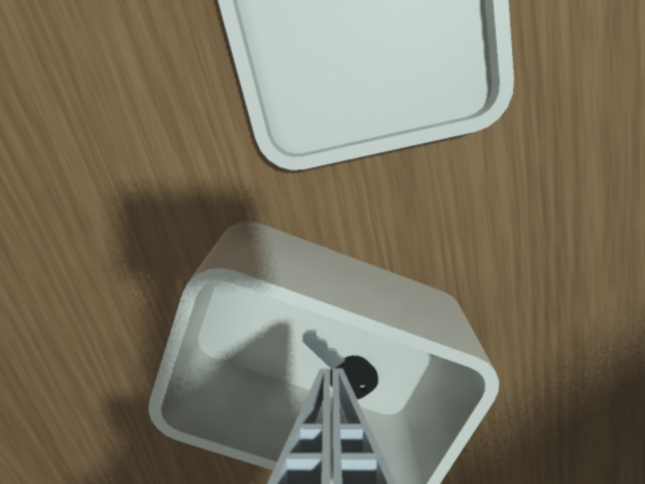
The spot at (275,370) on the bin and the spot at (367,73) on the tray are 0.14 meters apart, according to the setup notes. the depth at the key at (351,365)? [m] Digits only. 0.207
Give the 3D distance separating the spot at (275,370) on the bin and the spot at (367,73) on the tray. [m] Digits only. 0.14
